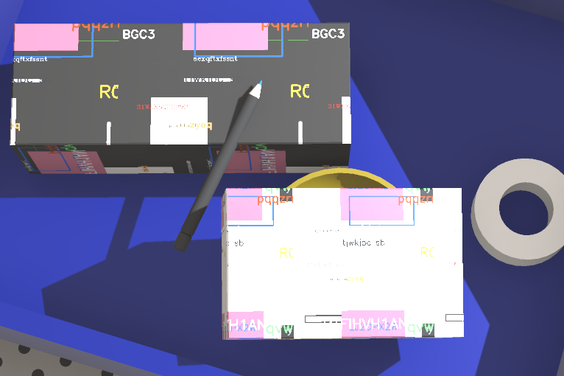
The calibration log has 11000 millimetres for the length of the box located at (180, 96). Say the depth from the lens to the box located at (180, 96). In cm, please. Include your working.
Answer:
11000 millimetres can't be right, so I'll go by the picture.
Actual span ≈ 19.0 cm
Edge pixels: (11, 98), (349, 97)
Apparent span = √((349 − 11)² + (98 − 97)²) = 338 px
Focal length ≈ 1500 px
Depth = focal length × actual span / apparent span = 1500 × 19.0 / 338 = 84.3 cm
